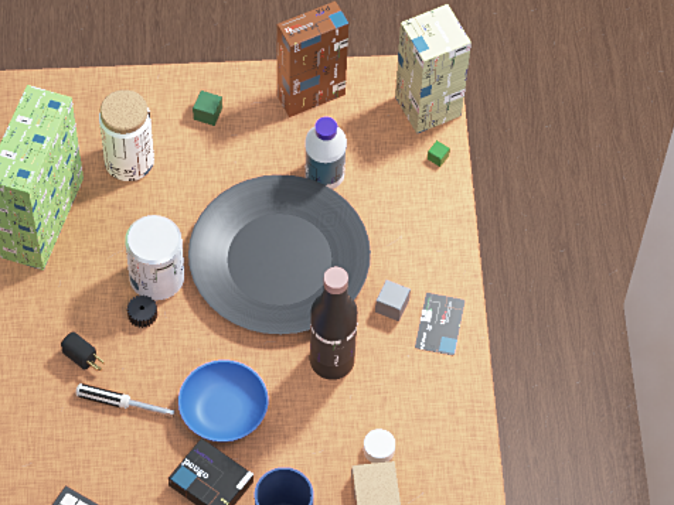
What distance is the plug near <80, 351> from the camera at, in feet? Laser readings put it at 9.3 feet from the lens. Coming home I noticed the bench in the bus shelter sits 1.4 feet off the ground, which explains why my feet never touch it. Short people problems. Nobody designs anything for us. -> 9.3 feet
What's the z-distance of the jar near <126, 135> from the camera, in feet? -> 9.5 feet
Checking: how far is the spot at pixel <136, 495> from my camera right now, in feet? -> 9.1 feet
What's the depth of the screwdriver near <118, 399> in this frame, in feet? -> 9.3 feet
